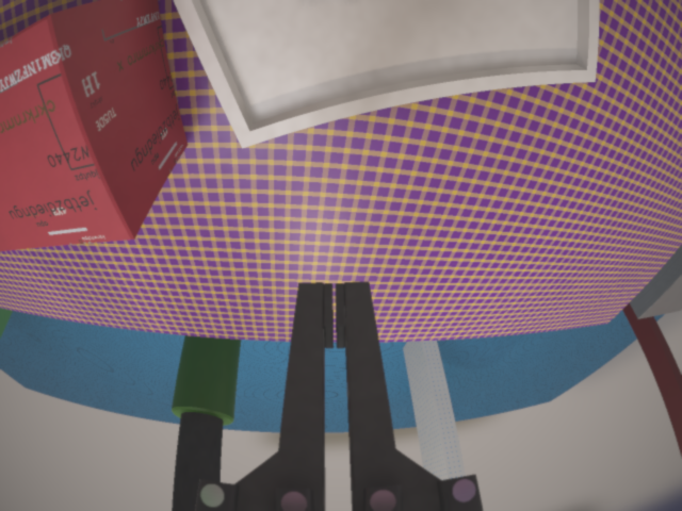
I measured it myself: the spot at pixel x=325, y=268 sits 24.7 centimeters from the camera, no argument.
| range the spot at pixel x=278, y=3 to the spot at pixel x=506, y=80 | 11.3 centimeters |
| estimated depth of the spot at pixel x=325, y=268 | 24.7 centimeters |
